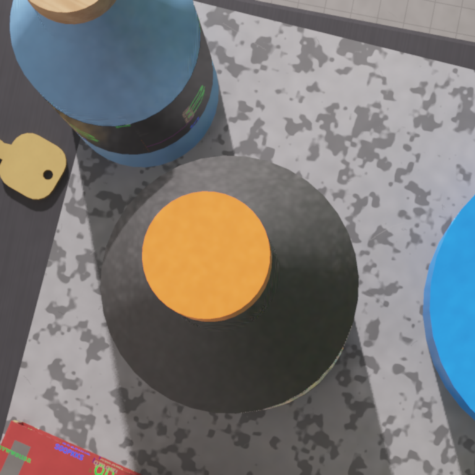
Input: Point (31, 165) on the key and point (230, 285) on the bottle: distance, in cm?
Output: ~32 cm
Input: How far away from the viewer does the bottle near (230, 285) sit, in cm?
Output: Depth: 45 cm.
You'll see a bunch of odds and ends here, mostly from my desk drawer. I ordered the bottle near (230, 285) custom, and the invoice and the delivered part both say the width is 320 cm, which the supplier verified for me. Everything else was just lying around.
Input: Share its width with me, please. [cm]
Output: That 320 cm doesn't fit this picture. I'd estimate 8 cm.
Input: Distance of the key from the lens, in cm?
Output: Roughly 76 cm from the viewpoint.
